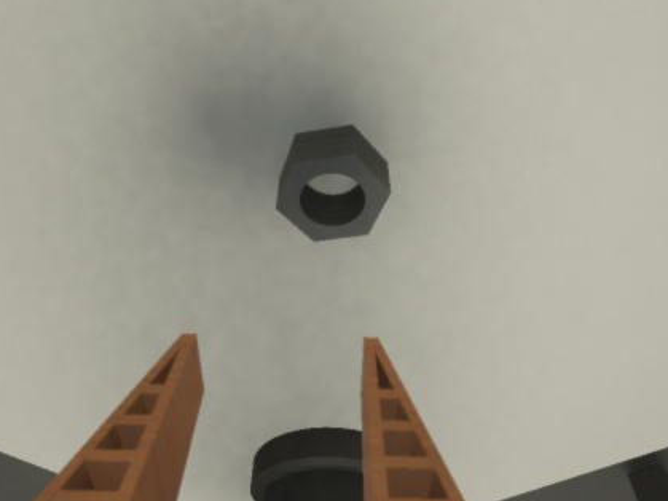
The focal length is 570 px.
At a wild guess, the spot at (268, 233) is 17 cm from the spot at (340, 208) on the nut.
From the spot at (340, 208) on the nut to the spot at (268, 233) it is 3 cm.
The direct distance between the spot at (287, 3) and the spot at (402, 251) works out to 10 cm.
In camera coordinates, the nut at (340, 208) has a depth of 19 cm.
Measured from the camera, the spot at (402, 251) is 22 cm away.
